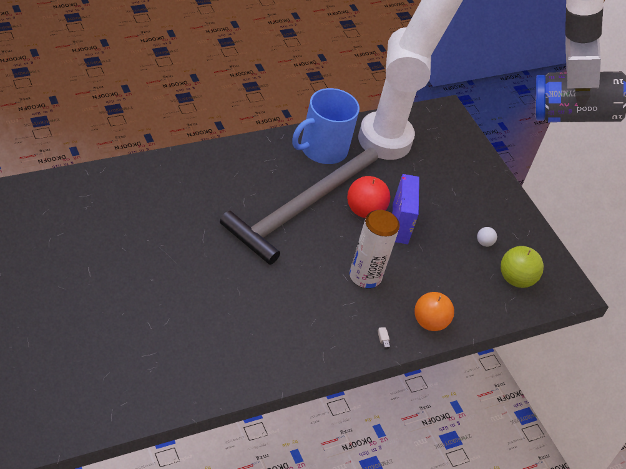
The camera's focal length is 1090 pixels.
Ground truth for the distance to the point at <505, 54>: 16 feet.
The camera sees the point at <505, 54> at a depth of 16 feet.
